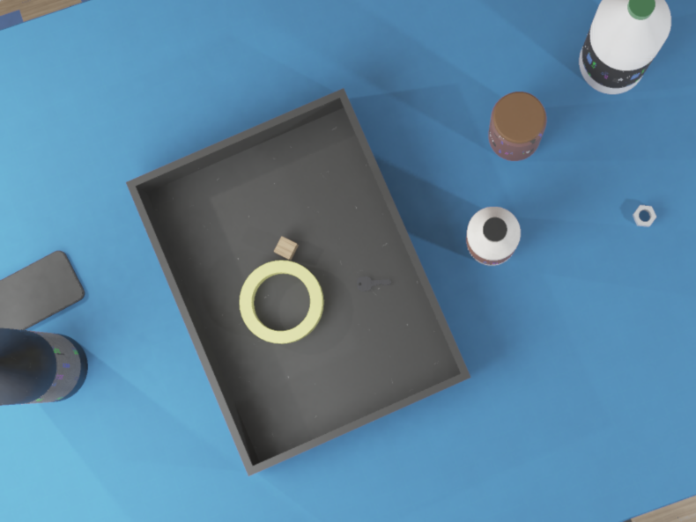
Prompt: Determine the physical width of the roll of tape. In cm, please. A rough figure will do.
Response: About 10cm across.

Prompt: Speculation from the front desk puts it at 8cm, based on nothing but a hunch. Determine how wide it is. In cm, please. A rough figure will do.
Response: Around 10cm, I'd say.

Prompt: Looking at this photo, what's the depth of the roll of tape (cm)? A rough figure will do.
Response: Maybe 192cm.

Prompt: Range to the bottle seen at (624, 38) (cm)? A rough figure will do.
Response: The depth is 173cm.

